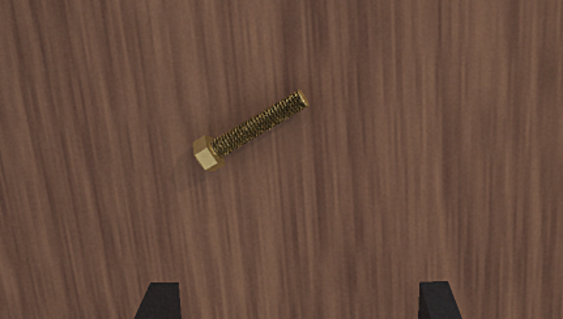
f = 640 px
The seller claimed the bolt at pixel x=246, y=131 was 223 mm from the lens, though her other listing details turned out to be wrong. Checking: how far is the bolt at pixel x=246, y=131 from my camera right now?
183 mm

